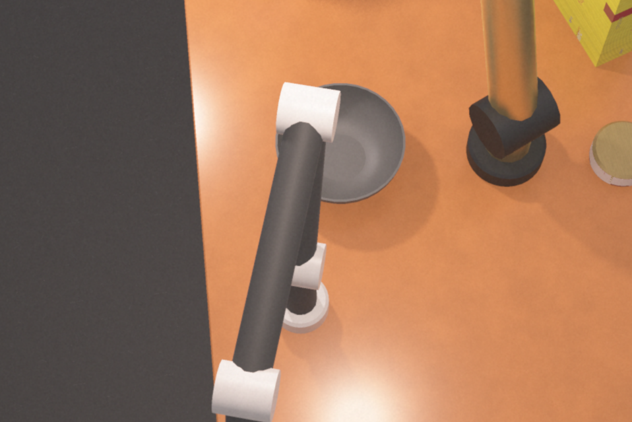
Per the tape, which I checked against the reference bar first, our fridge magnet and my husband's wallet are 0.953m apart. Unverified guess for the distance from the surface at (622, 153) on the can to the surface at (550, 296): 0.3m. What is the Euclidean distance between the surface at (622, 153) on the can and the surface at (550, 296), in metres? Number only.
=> 0.22
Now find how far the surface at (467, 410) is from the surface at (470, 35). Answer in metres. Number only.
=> 0.53
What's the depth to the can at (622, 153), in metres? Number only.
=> 1.86
